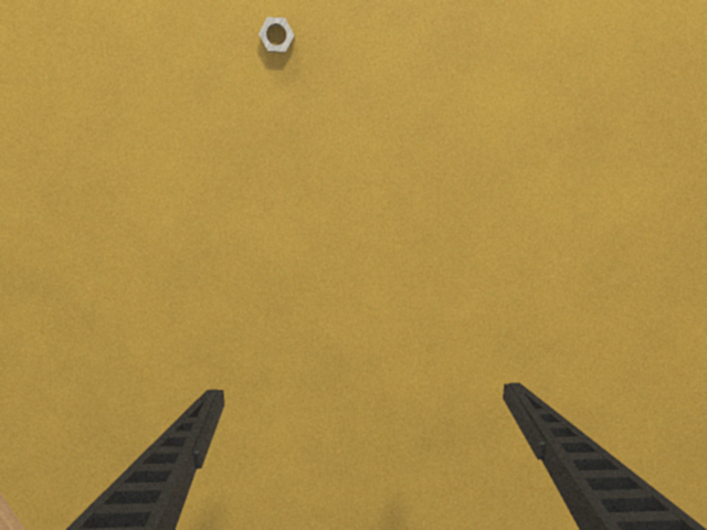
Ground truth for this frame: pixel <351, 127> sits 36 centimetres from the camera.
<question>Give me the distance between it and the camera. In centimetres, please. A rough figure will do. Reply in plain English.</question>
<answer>The stated value is 36 centimetres.</answer>
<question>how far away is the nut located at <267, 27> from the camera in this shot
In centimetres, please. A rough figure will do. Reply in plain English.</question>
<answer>33 centimetres.</answer>
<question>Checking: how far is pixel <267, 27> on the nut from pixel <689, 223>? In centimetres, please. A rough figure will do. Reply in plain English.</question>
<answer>35 centimetres</answer>
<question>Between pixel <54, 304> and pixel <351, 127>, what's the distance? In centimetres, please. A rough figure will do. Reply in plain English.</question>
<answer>27 centimetres</answer>
